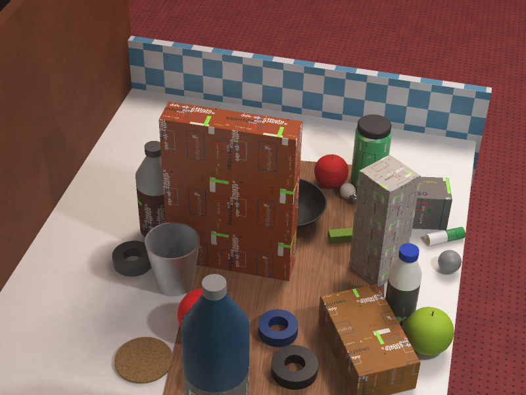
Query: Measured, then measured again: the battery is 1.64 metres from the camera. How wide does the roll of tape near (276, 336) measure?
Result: about 0.06 metres
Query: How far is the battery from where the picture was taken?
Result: 1.64 metres
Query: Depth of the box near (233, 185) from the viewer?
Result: about 1.46 metres
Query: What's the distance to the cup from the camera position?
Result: about 1.56 metres
